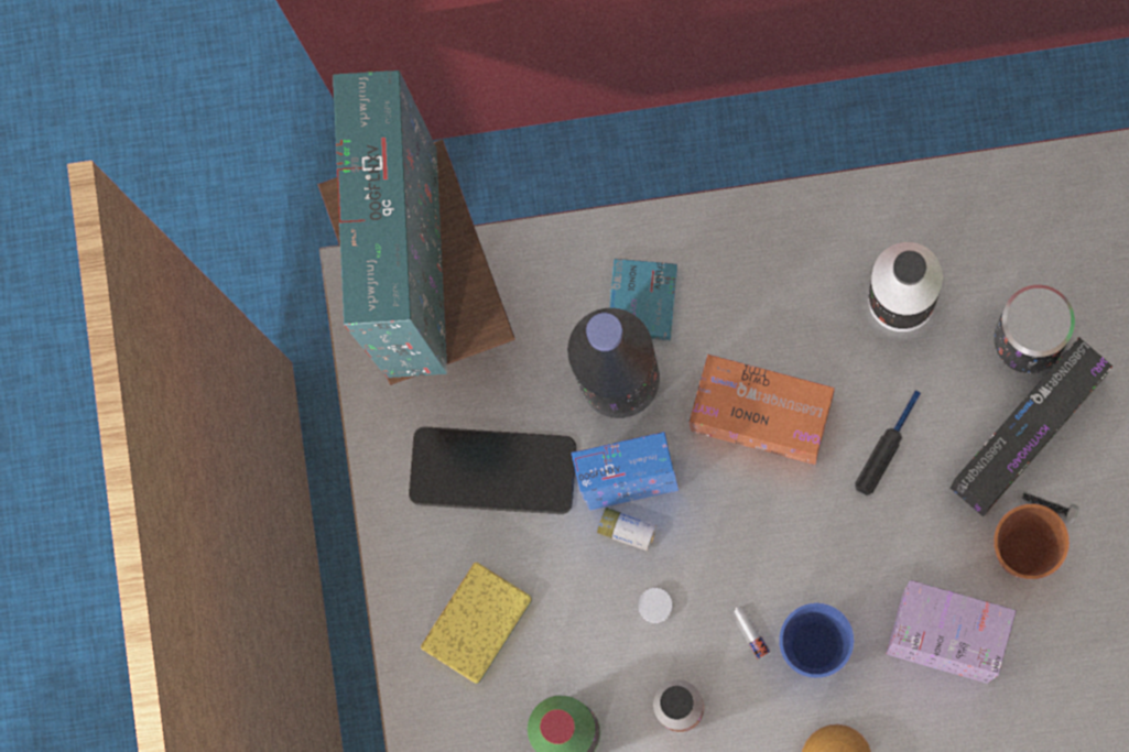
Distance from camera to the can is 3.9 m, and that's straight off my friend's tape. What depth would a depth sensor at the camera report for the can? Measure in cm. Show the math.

Depth = 390.0 cm, as given
There's nothing to calculate: the depth is 390.0 cm.
